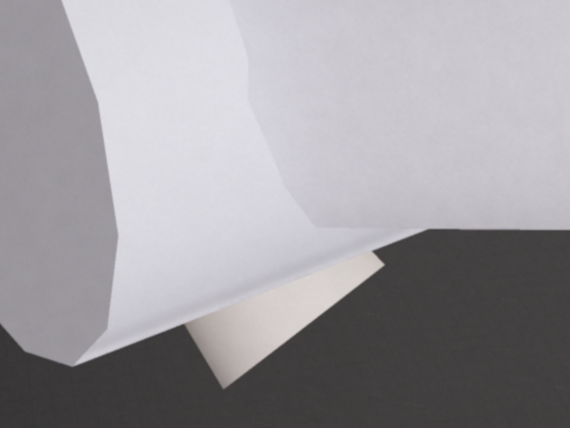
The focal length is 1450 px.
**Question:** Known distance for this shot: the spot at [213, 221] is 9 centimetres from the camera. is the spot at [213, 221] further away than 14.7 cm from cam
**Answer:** No.

